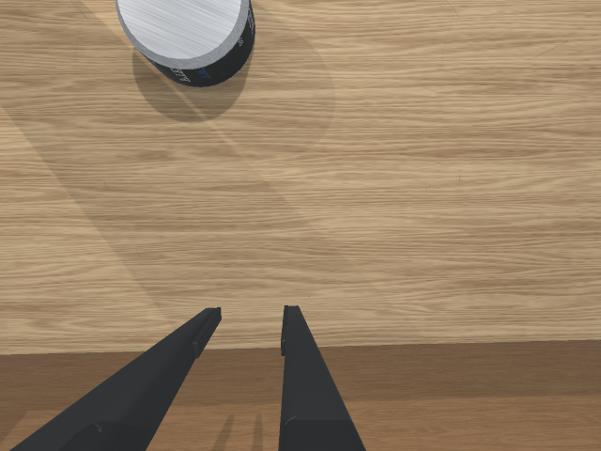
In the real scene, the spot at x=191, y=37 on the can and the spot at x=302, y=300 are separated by 0.199 m, point to point.
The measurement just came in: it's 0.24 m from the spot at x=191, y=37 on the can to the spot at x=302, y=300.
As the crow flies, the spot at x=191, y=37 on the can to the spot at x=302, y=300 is 0.24 m.
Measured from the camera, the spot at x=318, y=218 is 0.251 m away.
